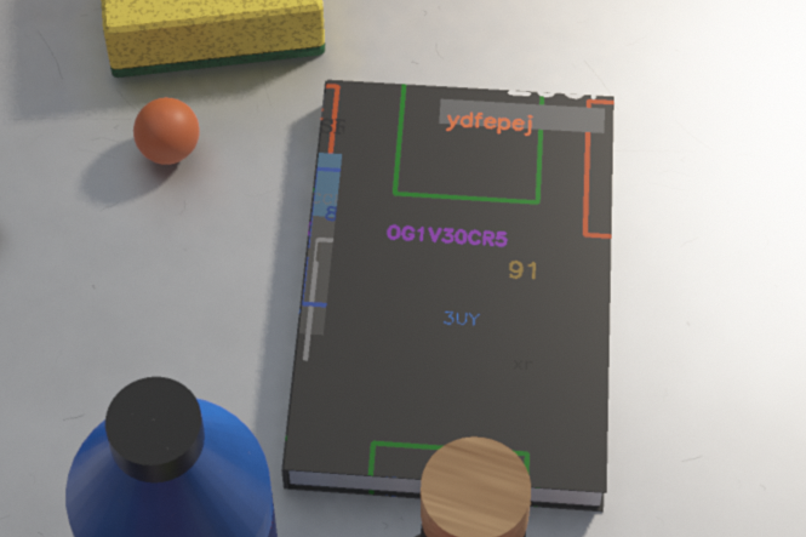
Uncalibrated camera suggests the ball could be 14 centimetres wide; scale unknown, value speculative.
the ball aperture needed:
2.7 centimetres.
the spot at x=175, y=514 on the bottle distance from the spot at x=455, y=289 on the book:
21.2 centimetres.
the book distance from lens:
88.3 centimetres.
